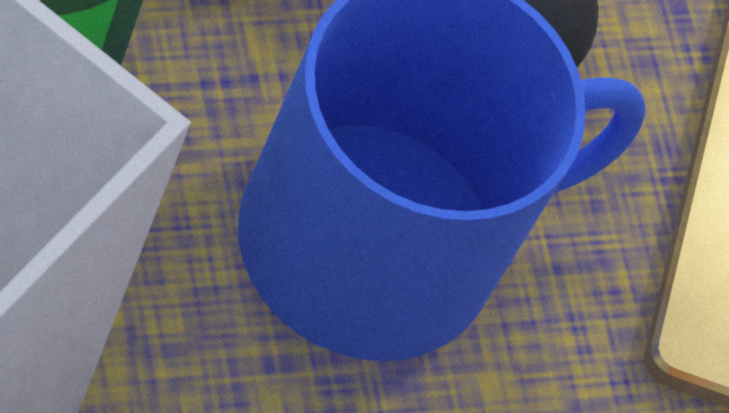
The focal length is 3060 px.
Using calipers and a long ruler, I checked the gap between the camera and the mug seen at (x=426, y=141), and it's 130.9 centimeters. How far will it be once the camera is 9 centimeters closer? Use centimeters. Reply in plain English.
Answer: That would be 121.9 centimeters.
